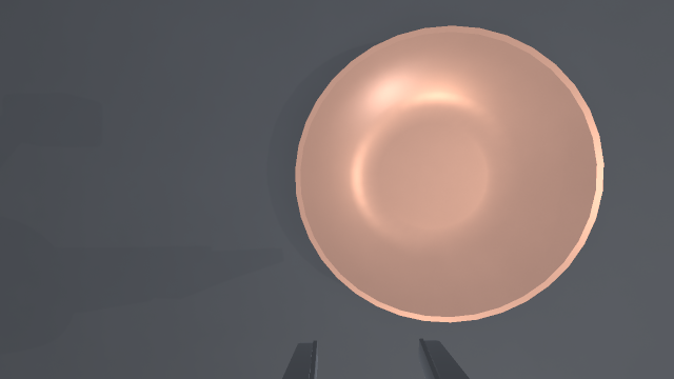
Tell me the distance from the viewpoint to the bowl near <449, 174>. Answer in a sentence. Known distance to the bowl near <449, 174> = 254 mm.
The bowl near <449, 174> has a depth from the camera of 254 mm.
